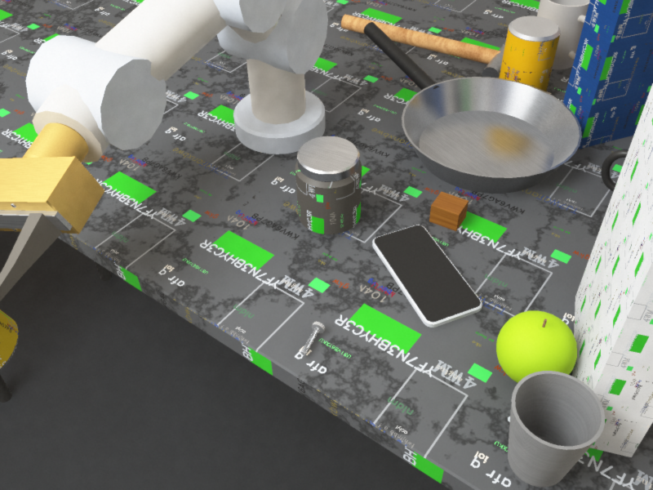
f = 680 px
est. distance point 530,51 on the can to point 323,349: 55.1 cm
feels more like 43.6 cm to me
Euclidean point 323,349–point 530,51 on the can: 55.1 cm
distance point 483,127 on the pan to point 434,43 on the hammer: 23.1 cm
